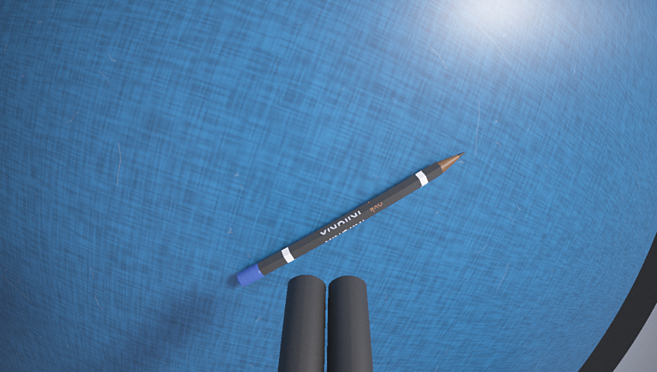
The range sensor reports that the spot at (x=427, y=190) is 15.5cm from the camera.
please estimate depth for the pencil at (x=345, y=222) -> Approximately 14.4cm.
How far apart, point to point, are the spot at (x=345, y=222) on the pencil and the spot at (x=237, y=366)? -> Approximately 11.9cm.
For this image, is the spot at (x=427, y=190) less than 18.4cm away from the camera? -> Yes.
